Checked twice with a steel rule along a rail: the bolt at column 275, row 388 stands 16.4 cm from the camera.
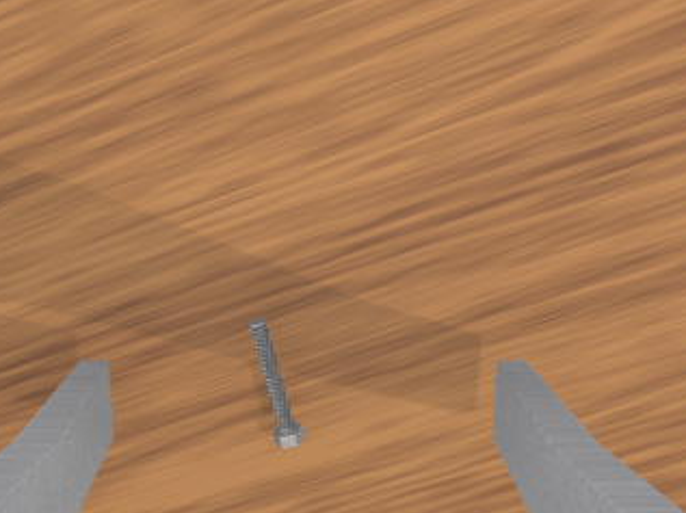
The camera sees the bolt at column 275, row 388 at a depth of 16.4 cm.
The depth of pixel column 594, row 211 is 15.9 cm.
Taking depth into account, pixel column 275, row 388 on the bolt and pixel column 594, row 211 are 7.9 cm apart.
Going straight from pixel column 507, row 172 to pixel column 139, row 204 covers 7.9 cm.
